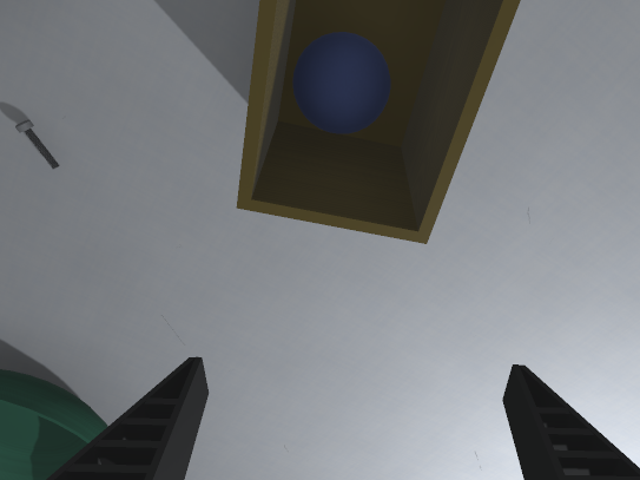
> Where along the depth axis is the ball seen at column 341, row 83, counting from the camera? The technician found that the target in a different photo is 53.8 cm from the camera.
That's 19.1 cm.
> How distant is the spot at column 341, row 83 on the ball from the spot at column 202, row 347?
My estimate is 22.8 cm.
